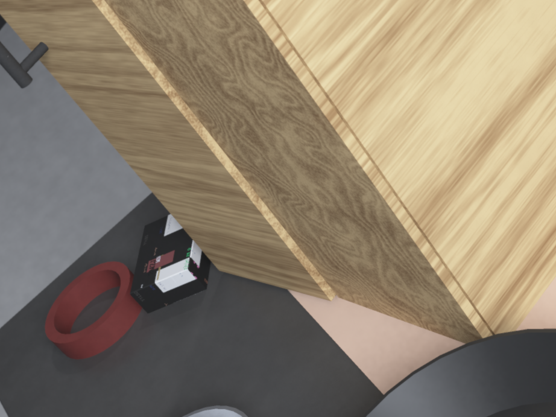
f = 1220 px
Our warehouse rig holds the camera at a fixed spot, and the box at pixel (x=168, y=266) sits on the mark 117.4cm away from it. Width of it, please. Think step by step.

Depth = 117.4 cm (given)
Edges: (134, 274), (199, 247)
Size in the image = √((199 − 134)² + (274 − 247)²) = 70 px
Real size = depth × size in the image / focal length = 117.4 × 70 / 1220 = 6.7 cm
